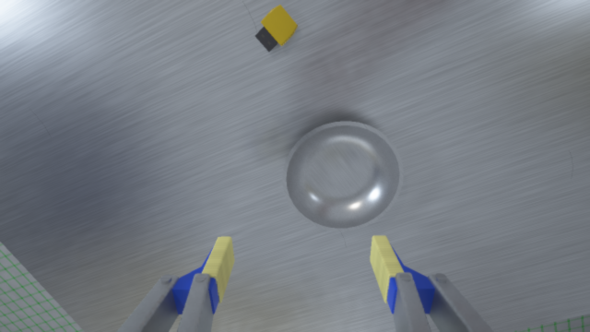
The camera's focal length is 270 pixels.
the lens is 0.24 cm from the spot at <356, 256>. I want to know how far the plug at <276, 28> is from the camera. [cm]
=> Approx. 18.4 cm
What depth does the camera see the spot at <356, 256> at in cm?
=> It looks closer to 25.9 cm, so I'd double-check that 0.24 cm.
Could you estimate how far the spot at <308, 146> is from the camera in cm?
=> Approx. 21 cm
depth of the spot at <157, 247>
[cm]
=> Approx. 26.4 cm
